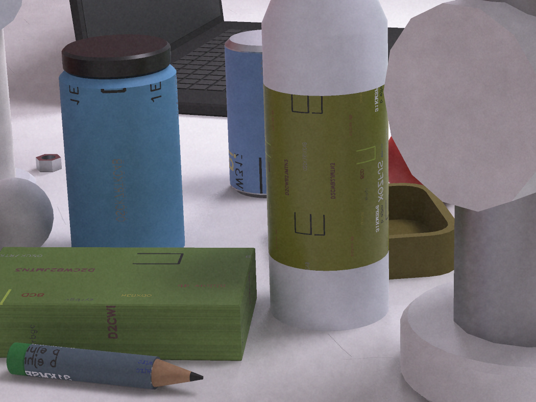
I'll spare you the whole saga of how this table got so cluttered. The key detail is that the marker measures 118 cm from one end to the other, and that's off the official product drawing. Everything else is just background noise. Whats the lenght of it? That 118 cm doesn't fit this picture. I'd estimate 118 mm.
